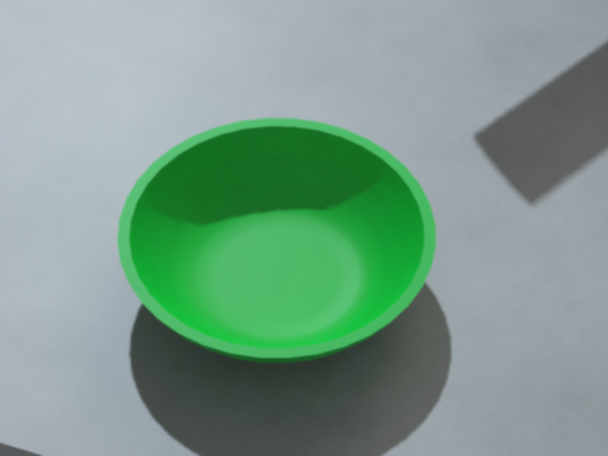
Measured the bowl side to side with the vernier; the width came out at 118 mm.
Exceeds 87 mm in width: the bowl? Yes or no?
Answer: yes
